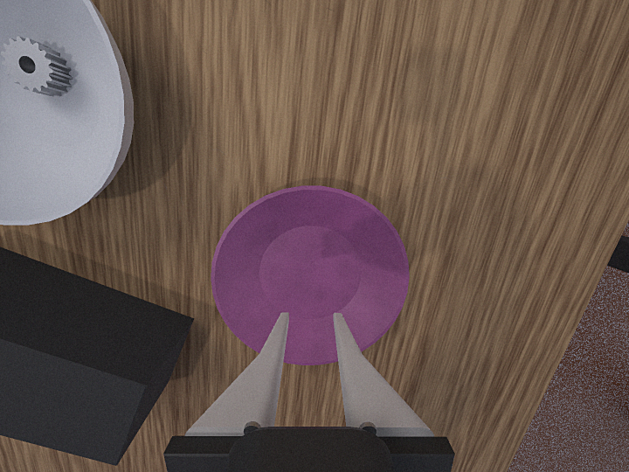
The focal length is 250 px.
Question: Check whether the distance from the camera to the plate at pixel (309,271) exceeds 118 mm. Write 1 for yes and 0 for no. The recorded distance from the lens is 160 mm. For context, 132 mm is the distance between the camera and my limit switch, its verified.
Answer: 1

